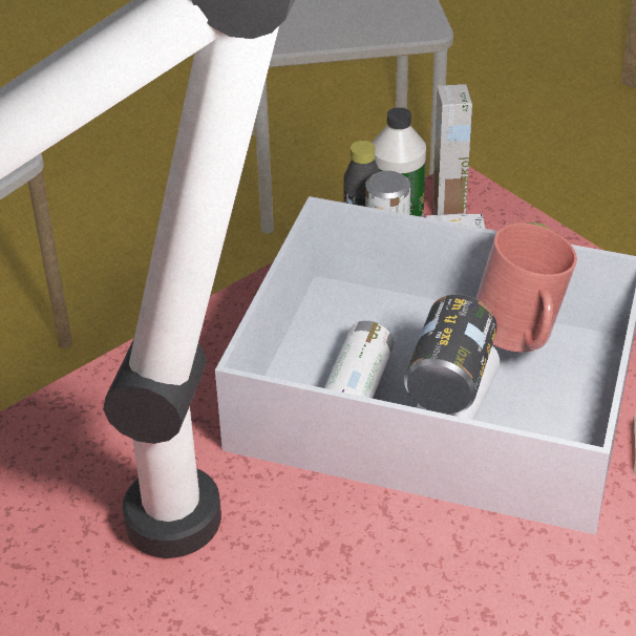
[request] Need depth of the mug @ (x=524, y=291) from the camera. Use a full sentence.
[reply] The distance between the lens and the mug @ (x=524, y=291) is 1.41 metres.
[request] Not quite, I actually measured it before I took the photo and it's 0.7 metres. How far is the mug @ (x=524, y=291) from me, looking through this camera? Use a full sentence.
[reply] The distance from the camera to the mug @ (x=524, y=291) is 0.7 metres.
